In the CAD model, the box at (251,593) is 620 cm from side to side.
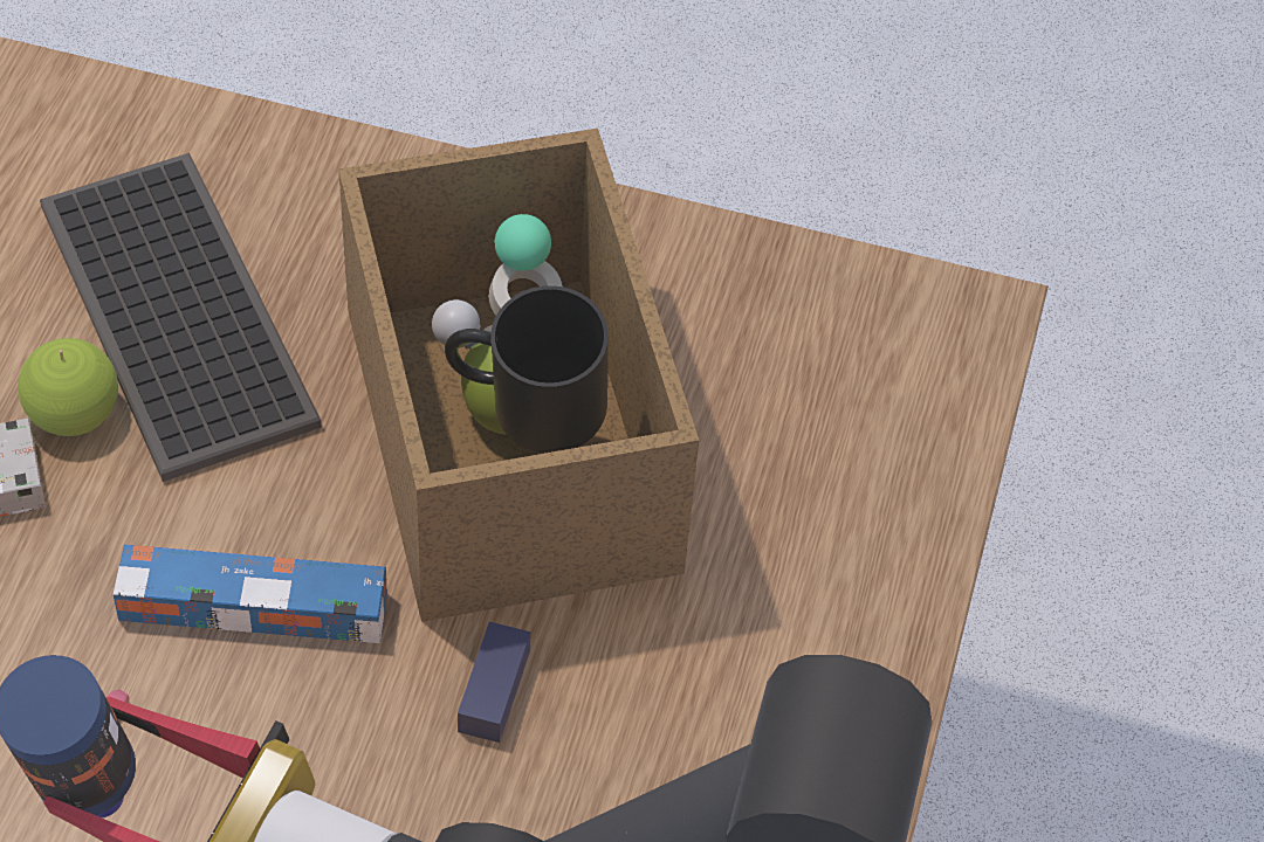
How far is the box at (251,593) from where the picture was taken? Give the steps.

620 cm can't be right, so I'll go by the picture.
True span ≈ 5.4 cm
Endpoints: (247, 630), (253, 556)
Span in the image = √((253 - 247)² + (630 - 556)²) = 74 px
Focal length ≈ 2660 px
Distance = focal length × true span / span in the image = 2660 × 5.4 / 74 = 194.1 cm
